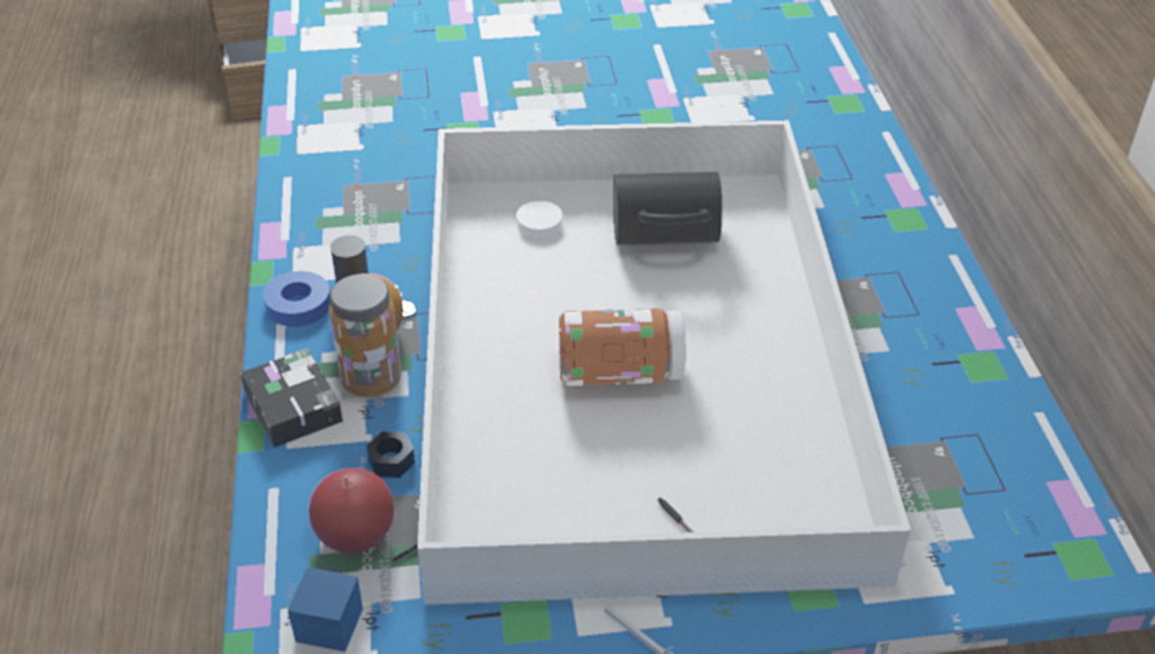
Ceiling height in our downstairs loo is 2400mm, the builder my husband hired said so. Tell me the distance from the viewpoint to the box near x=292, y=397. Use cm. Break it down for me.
Actual span: about 7.2 cm
Edge pixels: (254, 411), (327, 383)
Span in the image = sqrt((327 - 254)^2 + (411 - 383)^2) = 78 px
Focal length: about 1330 px
Depth = focal length * actual span / span in the image = 1330 * 7.2 / 78 = 122.8 cm
